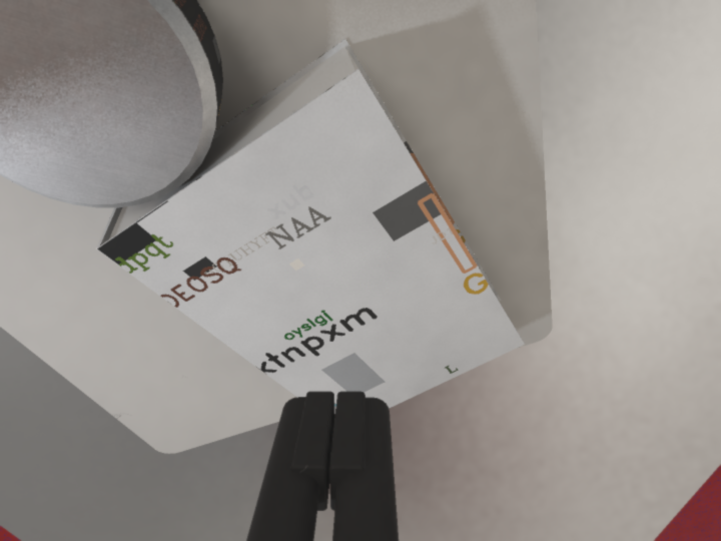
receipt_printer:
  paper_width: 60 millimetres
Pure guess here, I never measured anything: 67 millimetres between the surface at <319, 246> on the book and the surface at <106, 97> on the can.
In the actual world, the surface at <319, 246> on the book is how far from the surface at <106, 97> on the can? Estimated: 89 millimetres.
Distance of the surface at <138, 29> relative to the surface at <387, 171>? About 89 millimetres, straight-line.
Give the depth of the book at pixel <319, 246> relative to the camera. Approximately 194 millimetres.
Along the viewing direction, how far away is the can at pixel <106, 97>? Estimated at 146 millimetres.
